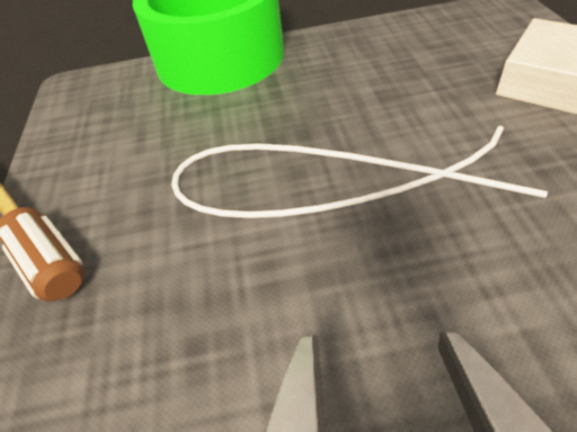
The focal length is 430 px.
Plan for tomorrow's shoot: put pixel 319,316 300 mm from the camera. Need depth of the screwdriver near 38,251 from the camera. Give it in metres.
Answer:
Approximately 0.182 metres
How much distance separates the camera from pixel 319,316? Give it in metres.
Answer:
Approximately 0.174 metres
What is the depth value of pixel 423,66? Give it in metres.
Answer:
Approximately 0.285 metres
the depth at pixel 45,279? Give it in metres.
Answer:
Approximately 0.175 metres
